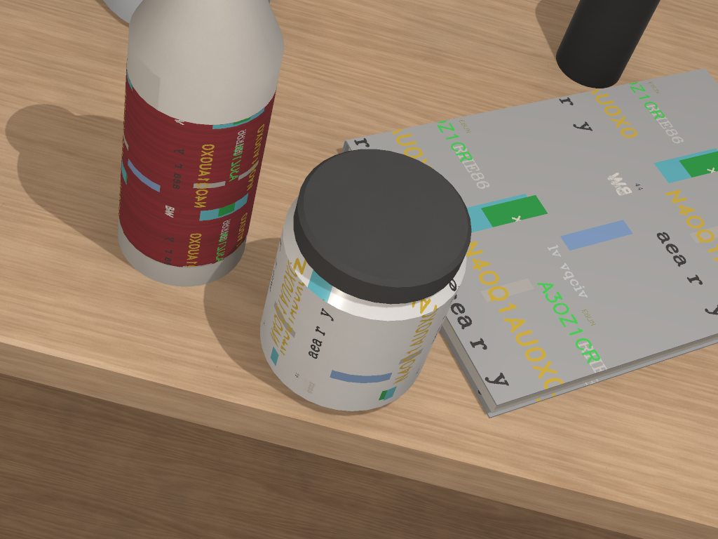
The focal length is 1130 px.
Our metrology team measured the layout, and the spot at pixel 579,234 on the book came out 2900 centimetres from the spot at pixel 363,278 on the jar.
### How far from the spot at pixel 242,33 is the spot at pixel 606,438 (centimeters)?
24.8 centimetres

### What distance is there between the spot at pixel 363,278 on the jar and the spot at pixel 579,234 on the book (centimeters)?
2900 centimetres can't be right. It looks like about 18.9 centimetres.

